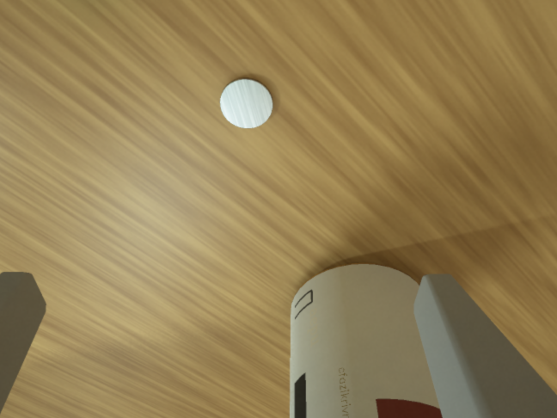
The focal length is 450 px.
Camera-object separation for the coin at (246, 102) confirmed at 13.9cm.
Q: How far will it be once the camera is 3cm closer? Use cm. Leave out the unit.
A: 10.9
